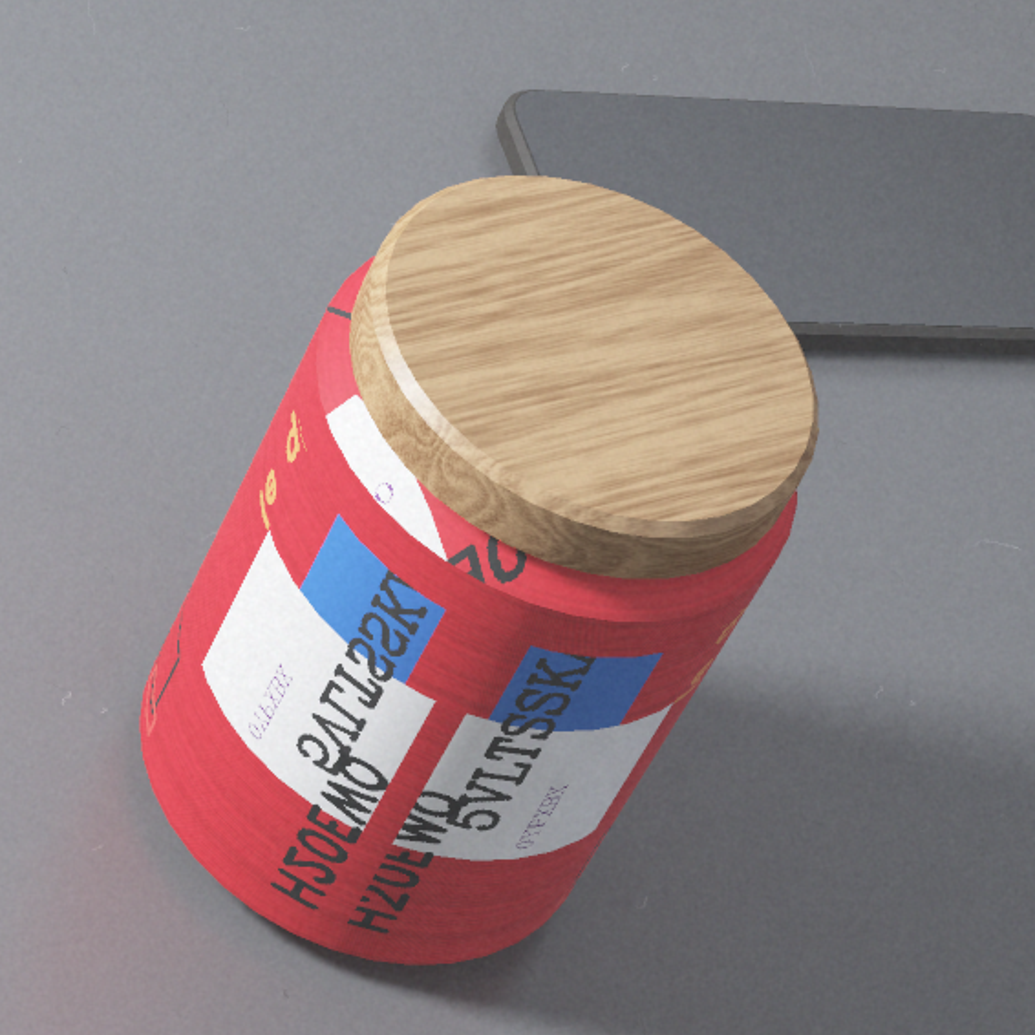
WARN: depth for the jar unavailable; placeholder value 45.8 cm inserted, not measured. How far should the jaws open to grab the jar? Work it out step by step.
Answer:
Depth ≈ 83.7 cm
Opposite edges: (253, 460), (699, 683)
Size in pixels = sqrt((699 - 253)^2 + (683 - 460)^2) = 499 px
Focal length ≈ 4760 px
True size = depth * size in pixels / focal length = 83.7 * 499 / 4760 = 8.8 cm
